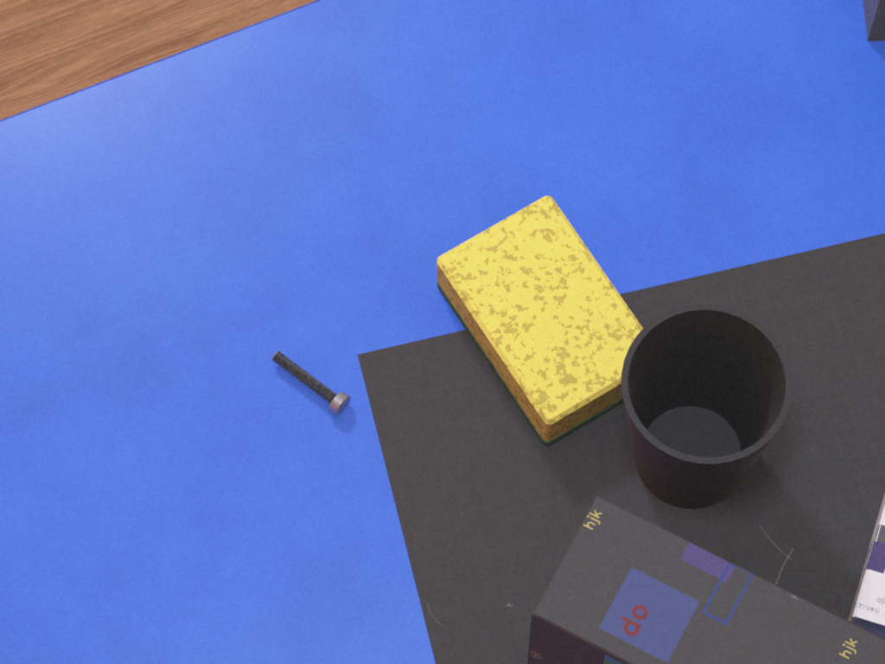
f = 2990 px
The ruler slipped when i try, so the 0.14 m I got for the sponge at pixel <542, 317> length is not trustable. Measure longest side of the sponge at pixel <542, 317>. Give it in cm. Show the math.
Depth ≈ 142.1 cm
Opposite edges: (487, 229), (608, 410)
Size in the image = √((608 − 487)² + (410 − 229)²) = 218 px
True size = depth × size in the image ÷ focal length = 142.1 × 218 ÷ 2990 = 10.4 cm
